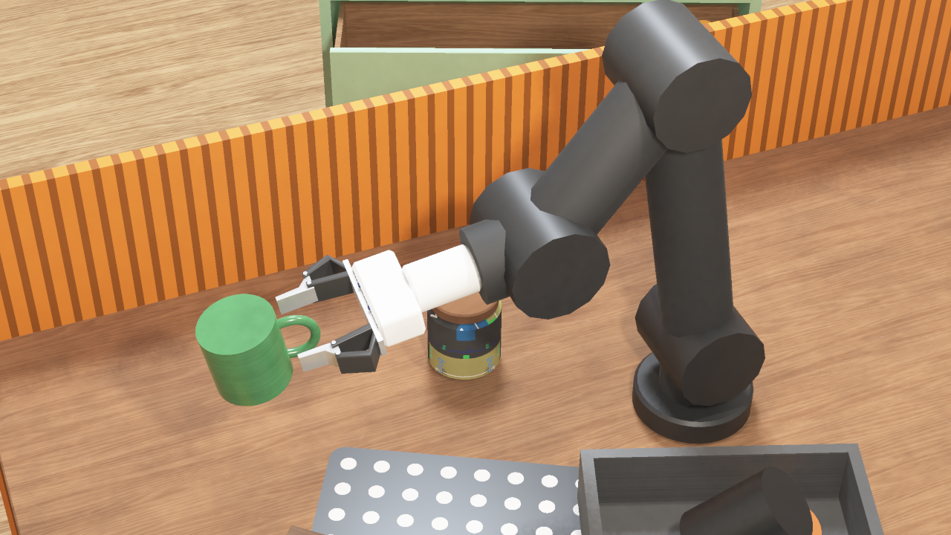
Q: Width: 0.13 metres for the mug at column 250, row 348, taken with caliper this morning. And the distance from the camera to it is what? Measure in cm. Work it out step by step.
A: Actual span ≈ 13.0 cm (given)
Endpoints: (203, 311), (291, 376)
Span in the image = √((291 − 203)² + (376 − 311)²) = 109 px
Focal length ≈ 1670 px
Distance = focal length × actual span / span in the image = 1670 × 13.0 / 109 = 199.2 cm
